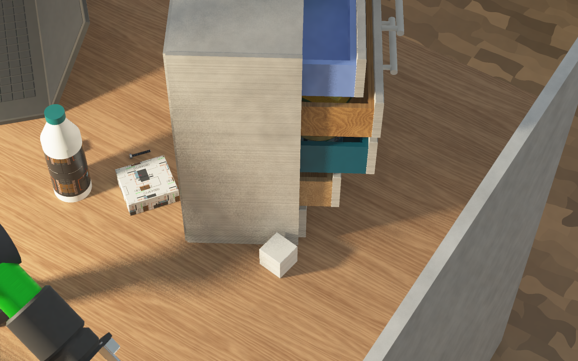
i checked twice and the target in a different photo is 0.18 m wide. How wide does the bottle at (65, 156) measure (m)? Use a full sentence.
The width of the bottle at (65, 156) is 0.06 m.

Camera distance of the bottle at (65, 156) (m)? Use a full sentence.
The bottle at (65, 156) has a depth from the camera of 1.68 m.

